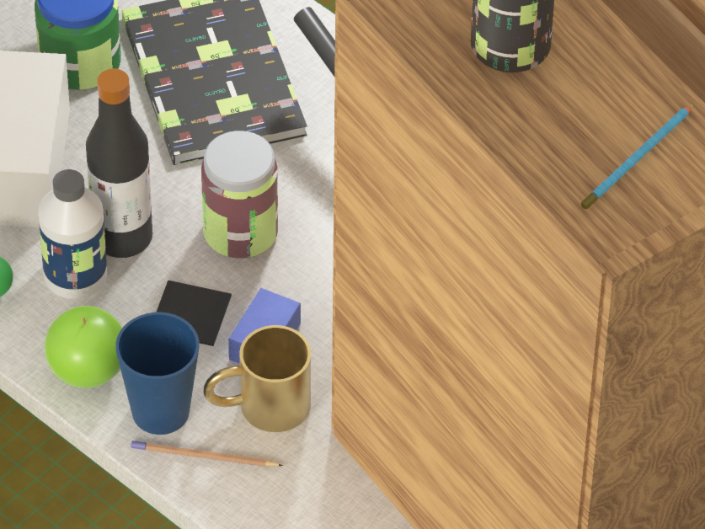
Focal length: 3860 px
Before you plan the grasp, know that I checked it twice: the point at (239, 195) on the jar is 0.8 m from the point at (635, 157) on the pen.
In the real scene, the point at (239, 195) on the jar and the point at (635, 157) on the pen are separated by 0.8 m, point to point.
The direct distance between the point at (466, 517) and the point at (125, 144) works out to 0.6 m.
